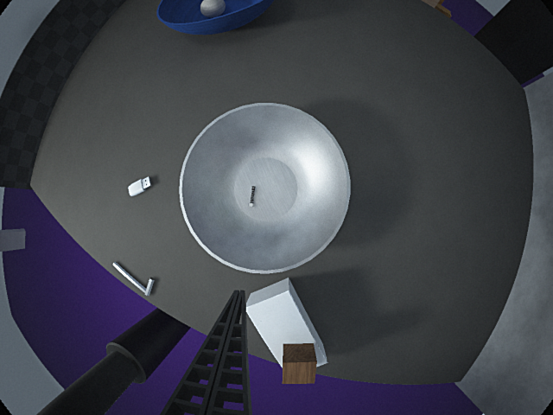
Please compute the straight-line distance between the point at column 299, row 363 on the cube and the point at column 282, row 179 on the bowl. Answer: approximately 183 mm
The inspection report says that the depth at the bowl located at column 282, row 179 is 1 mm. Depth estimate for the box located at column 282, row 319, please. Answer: approximately 182 mm
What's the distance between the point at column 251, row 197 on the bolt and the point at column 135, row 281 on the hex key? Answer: approximately 199 mm
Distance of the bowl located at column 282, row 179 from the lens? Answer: 1 mm can't be right. It looks like about 220 mm.
